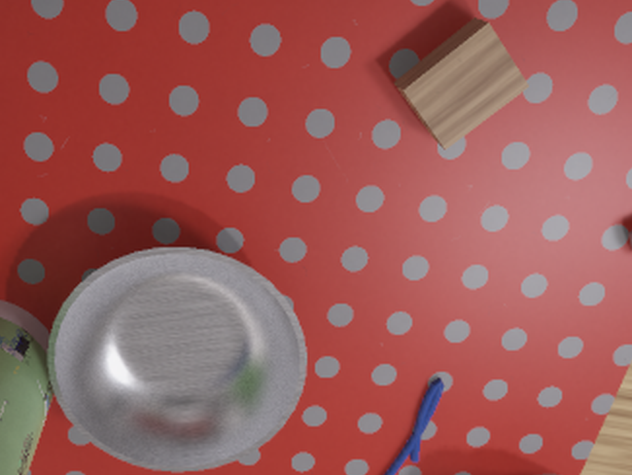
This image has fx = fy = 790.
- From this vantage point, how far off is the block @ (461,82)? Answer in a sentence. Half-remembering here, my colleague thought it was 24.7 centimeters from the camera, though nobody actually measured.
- The range from the camera to the block @ (461,82) is 31 centimeters.
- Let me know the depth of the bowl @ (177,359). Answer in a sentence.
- The camera sees the bowl @ (177,359) at a depth of 35.2 centimeters.
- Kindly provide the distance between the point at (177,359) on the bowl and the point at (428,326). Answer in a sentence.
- Measured in 3D, the distance from the point at (177,359) on the bowl to the point at (428,326) is 11.6 centimeters.
